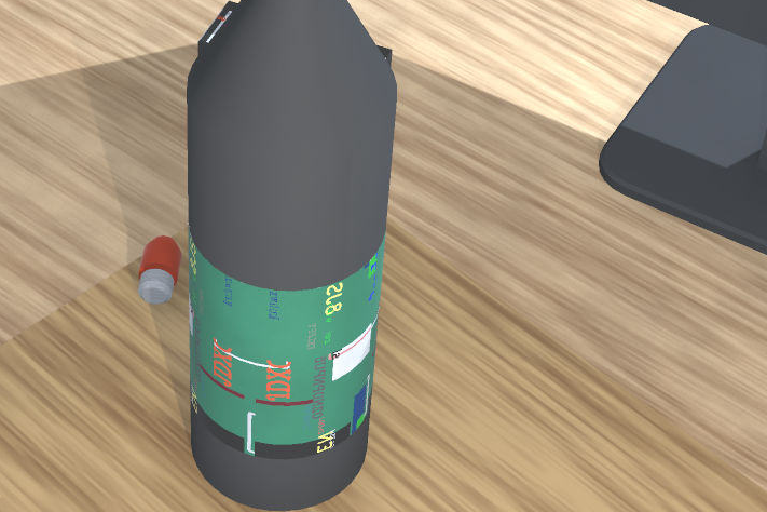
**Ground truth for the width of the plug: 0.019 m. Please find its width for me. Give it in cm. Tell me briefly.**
According to the information above, 1.9 cm.

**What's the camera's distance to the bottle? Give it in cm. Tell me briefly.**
That's 78.8 cm.

